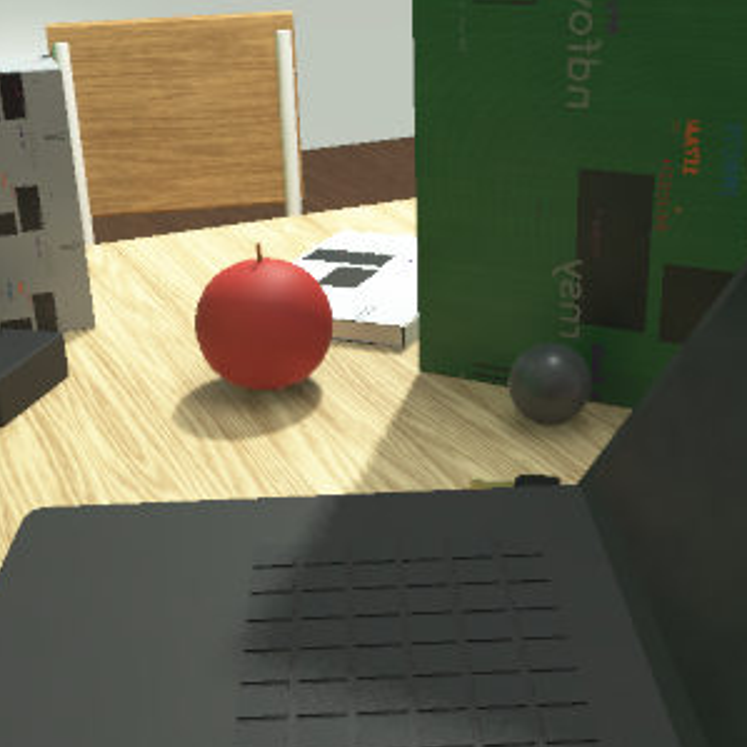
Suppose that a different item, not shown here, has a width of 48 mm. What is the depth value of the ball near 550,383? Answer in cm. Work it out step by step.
Physical size ≈ 3.8 cm
Edges: (510, 383), (590, 383)
Size in the image = 590 - 510 = 80 px
Focal length ≈ 1290 px
Depth = focal length × physical size / size in the image = 1290 × 3.8 / 80 = 61.3 cm
